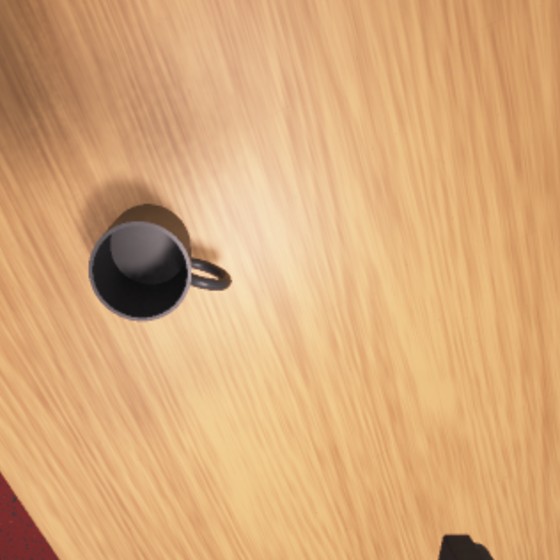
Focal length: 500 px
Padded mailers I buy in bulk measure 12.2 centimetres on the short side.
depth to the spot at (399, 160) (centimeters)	48.3
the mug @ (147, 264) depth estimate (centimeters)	46.2
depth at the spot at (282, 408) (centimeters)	53.3
